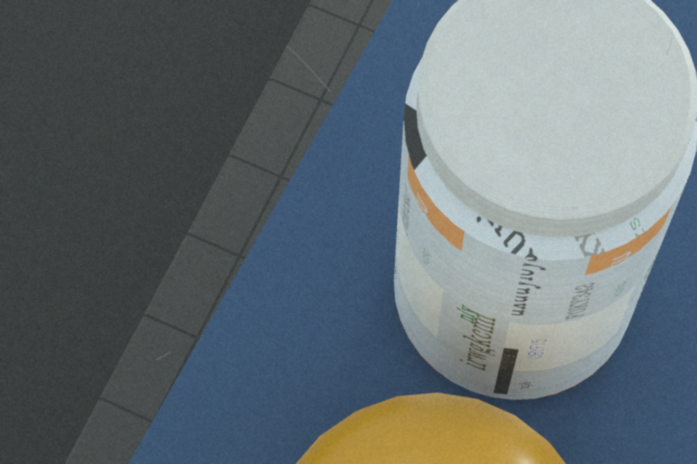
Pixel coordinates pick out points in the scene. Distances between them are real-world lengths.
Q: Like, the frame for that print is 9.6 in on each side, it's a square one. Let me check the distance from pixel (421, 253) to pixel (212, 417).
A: Around 3.9 in.
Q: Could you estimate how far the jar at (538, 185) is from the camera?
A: Around 17.1 in.
